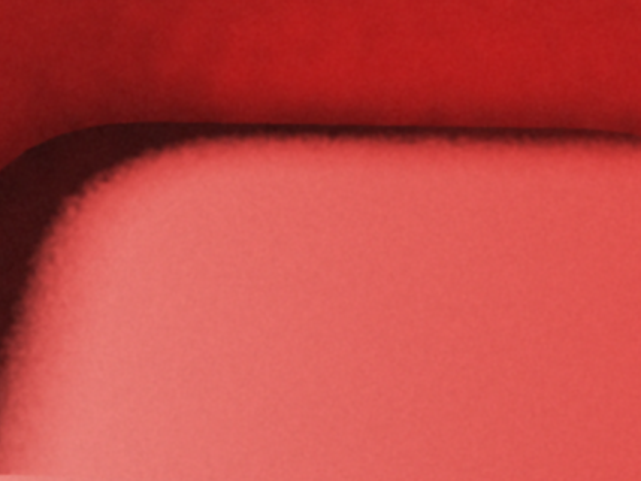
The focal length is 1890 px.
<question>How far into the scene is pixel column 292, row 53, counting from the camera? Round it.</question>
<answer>37 cm</answer>
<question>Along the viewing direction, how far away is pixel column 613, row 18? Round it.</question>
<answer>36 cm</answer>
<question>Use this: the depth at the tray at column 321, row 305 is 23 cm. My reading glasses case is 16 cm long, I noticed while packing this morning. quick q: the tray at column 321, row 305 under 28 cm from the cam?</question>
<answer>yes</answer>
